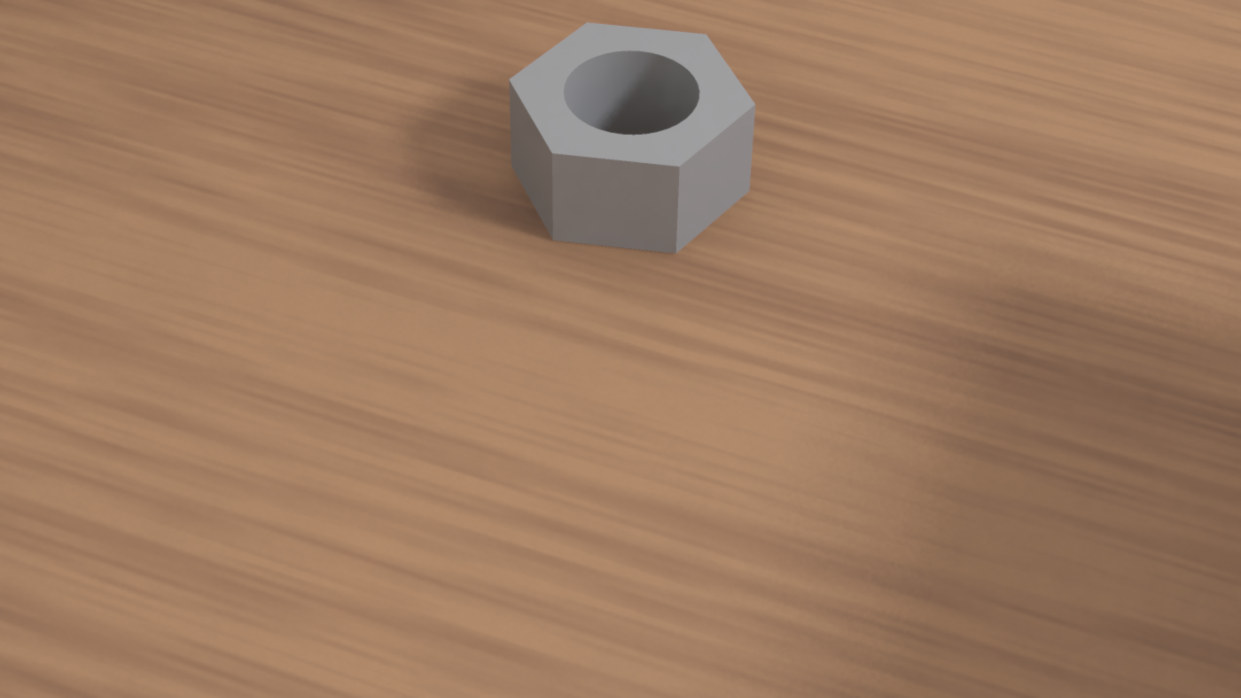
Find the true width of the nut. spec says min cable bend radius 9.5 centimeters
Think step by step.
Distance from the camera: about 40.8 cm
Opposite edges: (510, 126), (751, 149)
Size in the image = sqrt((751 - 510)^2 + (149 - 126)^2) = 242 px
Focal length: about 2270 px
Physical size = distance from the camera * size in the image / focal length = 40.8 * 242 / 2270 = 4.3 cm
